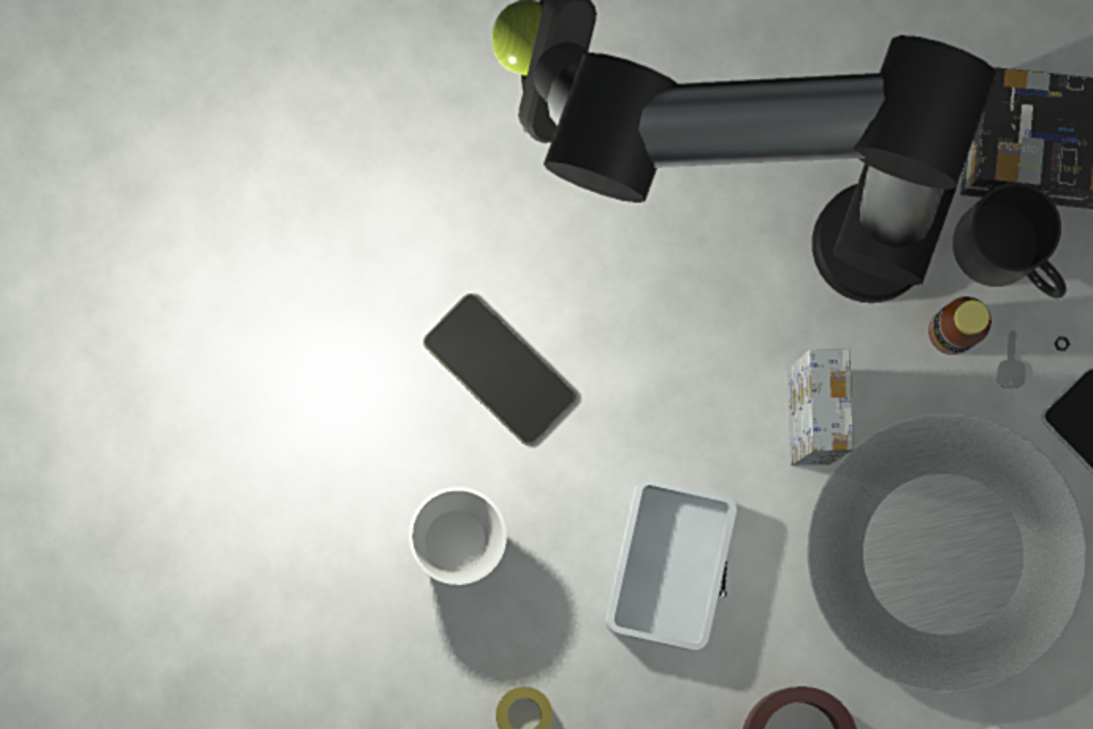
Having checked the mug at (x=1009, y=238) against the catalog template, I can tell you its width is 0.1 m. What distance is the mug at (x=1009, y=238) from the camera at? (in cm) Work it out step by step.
Real size = 10.0 cm (from the question)
Edges: (952, 240), (1058, 240)
Size in the image = 1058 - 952 = 106 px
Focal length: about 3340 px
Depth = focal length * real size / size in the image = 3340 * 10.0 / 106 = 315.1 cm
